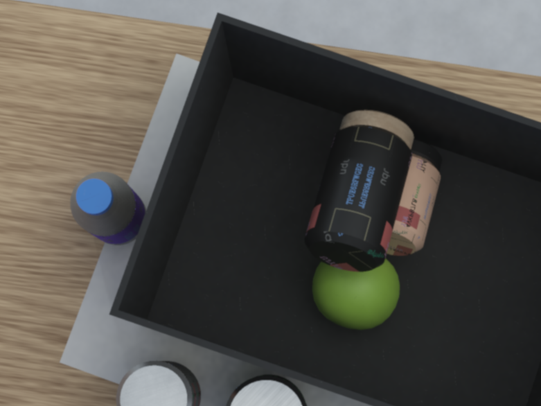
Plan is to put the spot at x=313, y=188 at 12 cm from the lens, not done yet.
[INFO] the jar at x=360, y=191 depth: 113.4 cm
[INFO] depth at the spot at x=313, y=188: 129.9 cm
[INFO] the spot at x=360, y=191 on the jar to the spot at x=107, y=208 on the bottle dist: 21.5 cm
